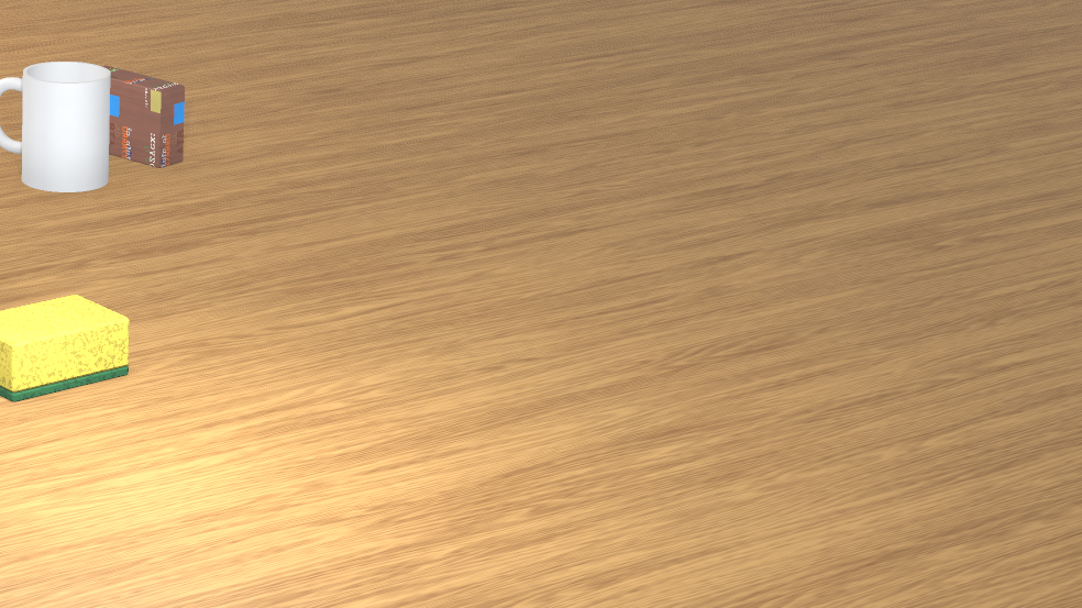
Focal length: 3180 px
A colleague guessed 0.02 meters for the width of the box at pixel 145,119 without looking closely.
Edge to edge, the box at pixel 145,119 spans 0.06 meters.
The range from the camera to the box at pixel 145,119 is 2.57 meters.
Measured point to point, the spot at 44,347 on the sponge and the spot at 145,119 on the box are 0.54 meters apart.
